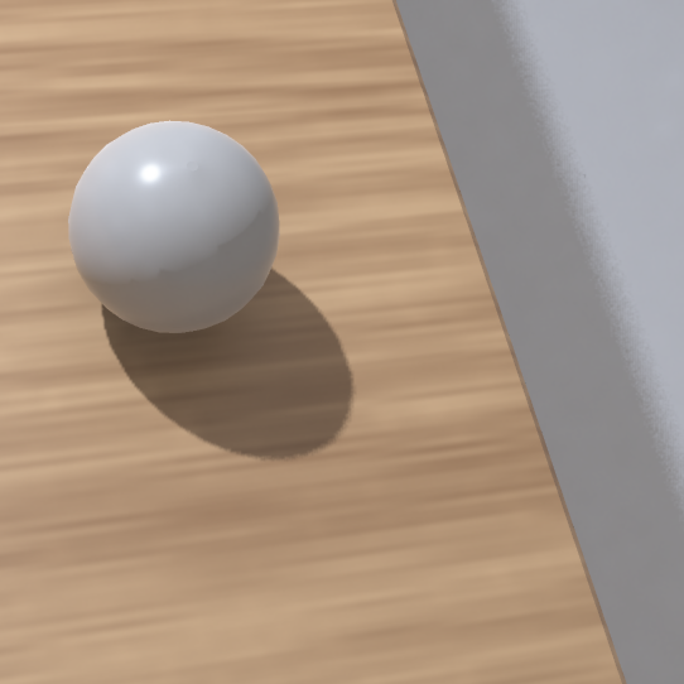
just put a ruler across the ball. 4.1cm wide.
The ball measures 4.1cm across.
